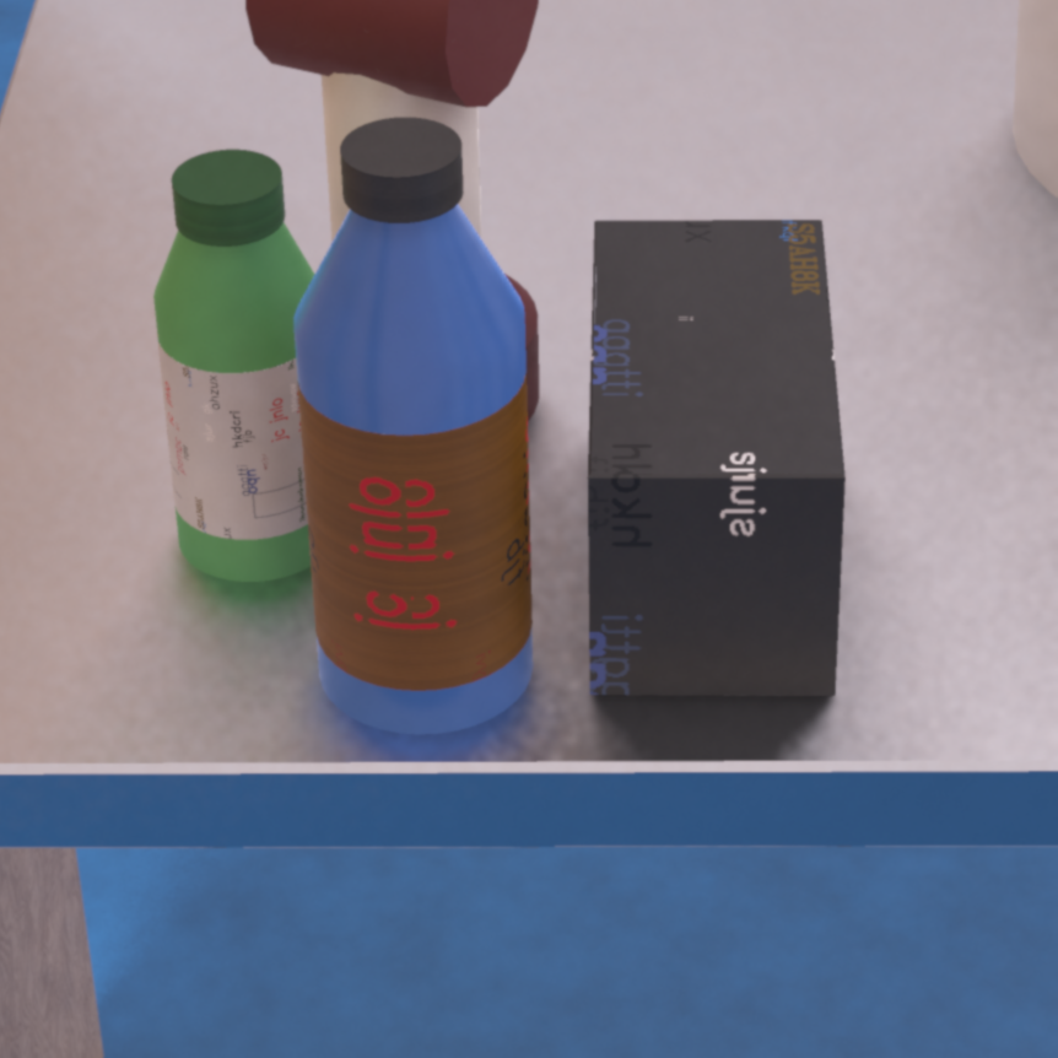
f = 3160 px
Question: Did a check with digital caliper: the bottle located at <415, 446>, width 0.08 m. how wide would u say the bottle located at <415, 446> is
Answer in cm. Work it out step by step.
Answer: True size ≈ 8.0 cm (from the question)
So the width is 8.0 cm.
